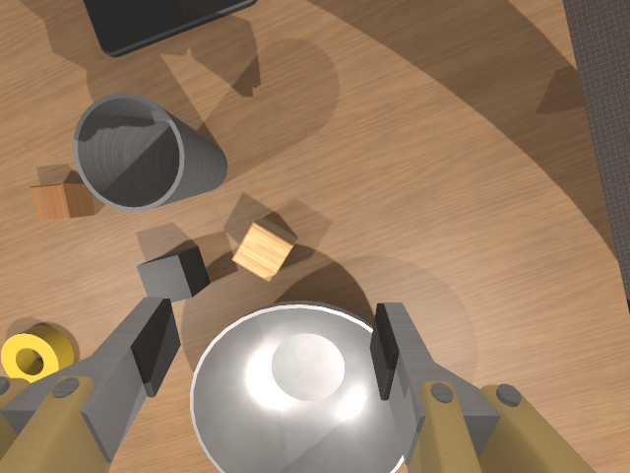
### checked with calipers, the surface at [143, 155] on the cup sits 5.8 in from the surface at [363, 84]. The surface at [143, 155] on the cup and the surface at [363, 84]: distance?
5.8 in

